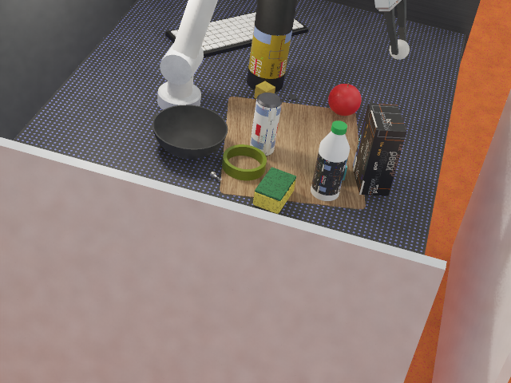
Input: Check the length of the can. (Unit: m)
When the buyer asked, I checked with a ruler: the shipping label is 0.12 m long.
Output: ~0.12 m
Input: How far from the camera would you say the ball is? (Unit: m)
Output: ~1.7 m
